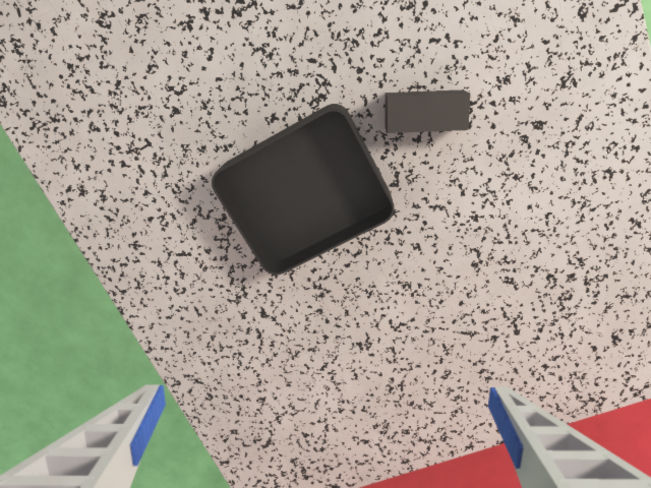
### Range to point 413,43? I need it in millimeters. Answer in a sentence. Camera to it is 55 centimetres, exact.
The stated value is 550 mm.

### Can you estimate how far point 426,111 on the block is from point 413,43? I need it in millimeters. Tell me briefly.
75 mm

